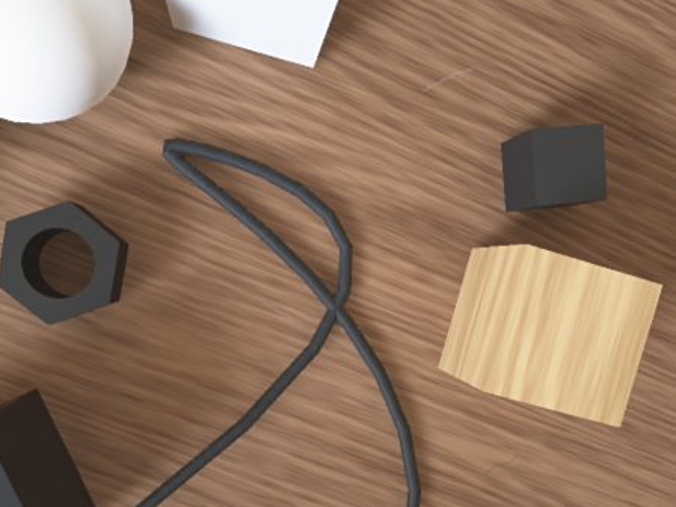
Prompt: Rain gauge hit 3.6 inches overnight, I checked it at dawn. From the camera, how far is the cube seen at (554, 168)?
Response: around 9.6 inches

